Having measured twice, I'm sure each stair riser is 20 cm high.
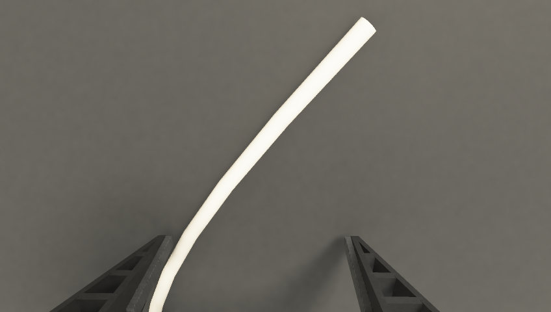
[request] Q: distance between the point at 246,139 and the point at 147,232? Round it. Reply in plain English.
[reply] Around 5 cm, point to point.
